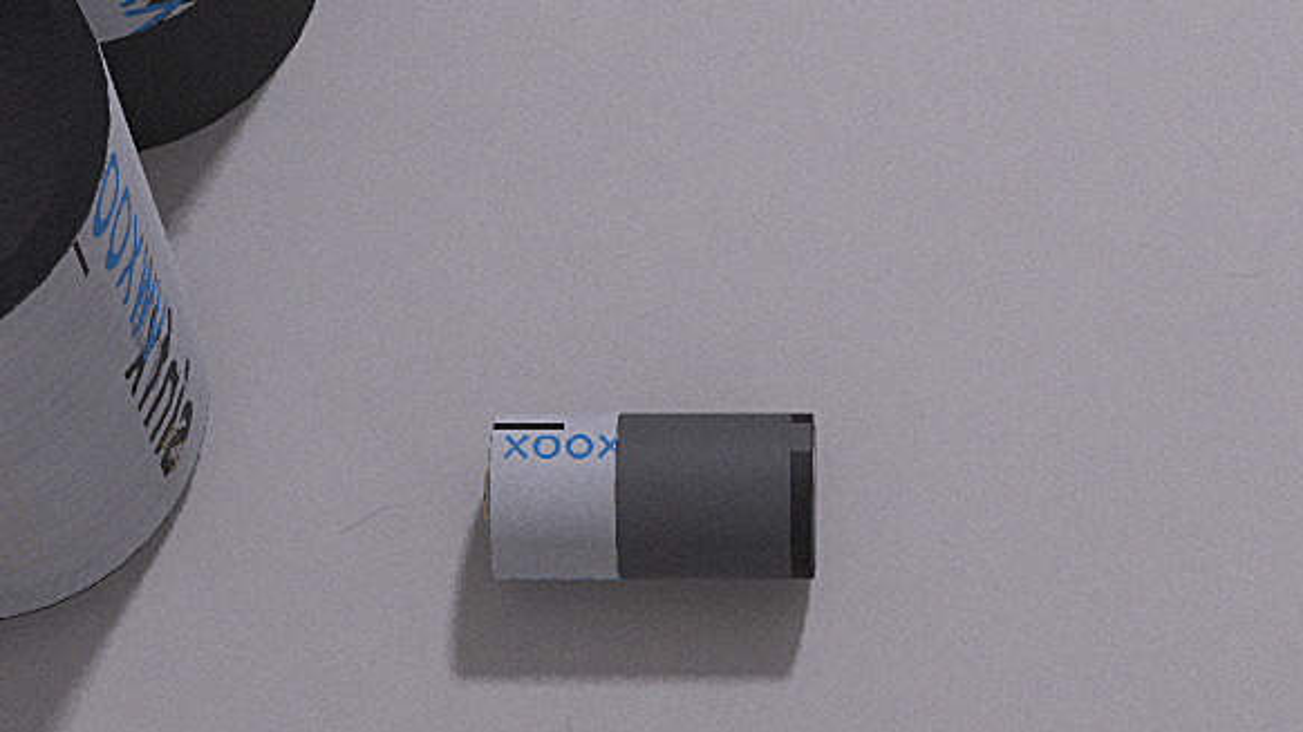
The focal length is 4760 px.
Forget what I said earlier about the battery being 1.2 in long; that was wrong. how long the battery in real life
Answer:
Roughly 2 in at its longest.
